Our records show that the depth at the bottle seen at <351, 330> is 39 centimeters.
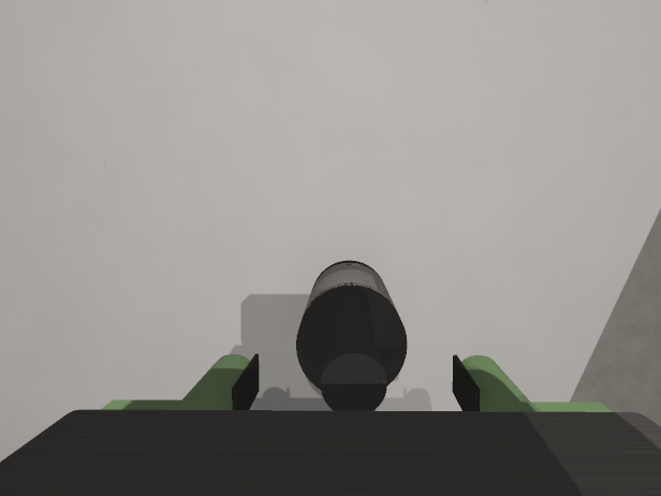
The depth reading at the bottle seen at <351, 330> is 39 centimeters.
